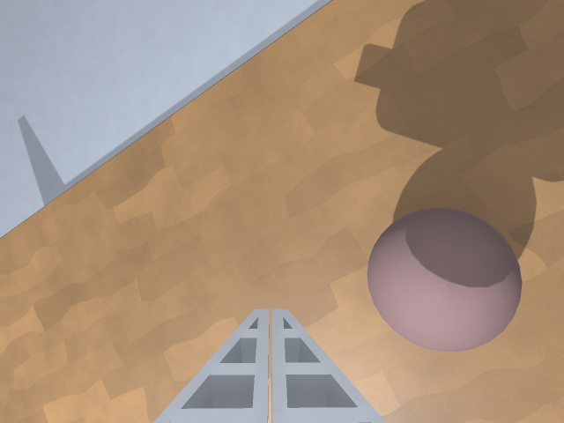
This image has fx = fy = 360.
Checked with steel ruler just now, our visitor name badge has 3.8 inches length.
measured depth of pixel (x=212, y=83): 46 inches
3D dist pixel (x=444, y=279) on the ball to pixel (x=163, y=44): 52 inches
